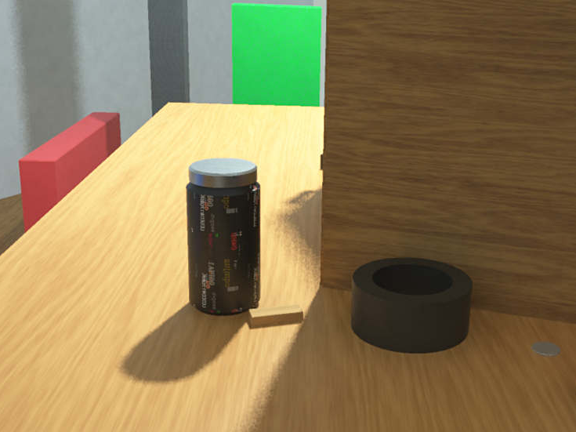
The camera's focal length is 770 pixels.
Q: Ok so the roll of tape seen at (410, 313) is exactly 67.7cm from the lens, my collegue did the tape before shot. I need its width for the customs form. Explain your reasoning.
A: Depth = 67.7 cm (your figure)
Opposite edges: (352, 301), (469, 310)
Span in the image = sqrt((469 - 352)**2 + (310 - 301)**2) = 117 px
Real span = depth * span in the image / focal length = 67.7 * 117 / 770 = 10.3 cm
